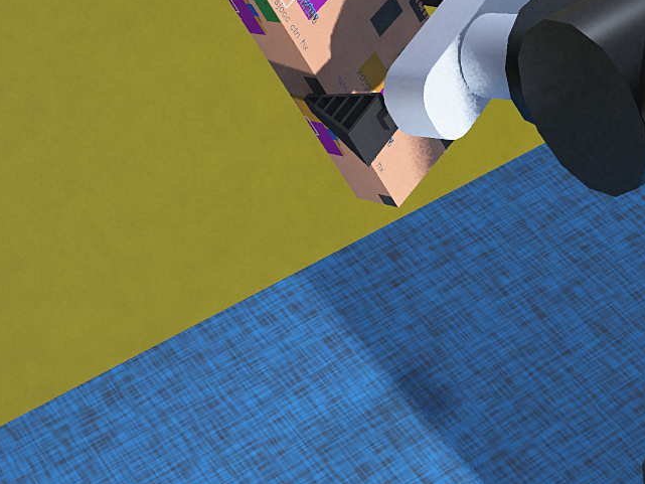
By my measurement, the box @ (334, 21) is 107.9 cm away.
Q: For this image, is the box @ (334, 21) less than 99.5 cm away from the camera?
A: No.
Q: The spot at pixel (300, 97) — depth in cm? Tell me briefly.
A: That's 111.5 cm.
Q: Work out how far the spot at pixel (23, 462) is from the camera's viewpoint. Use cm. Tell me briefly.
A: 123.4 cm from the camera.
